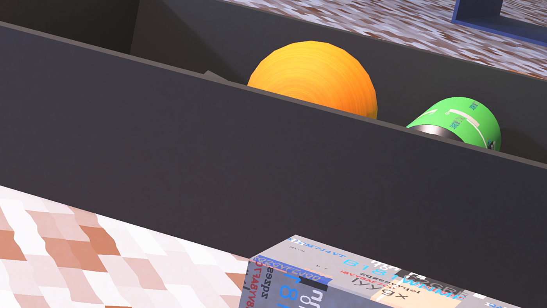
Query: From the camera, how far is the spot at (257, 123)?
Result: 576 mm.
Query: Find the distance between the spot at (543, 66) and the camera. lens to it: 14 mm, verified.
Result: 14 mm can't be right. It looks like about 1562 mm.
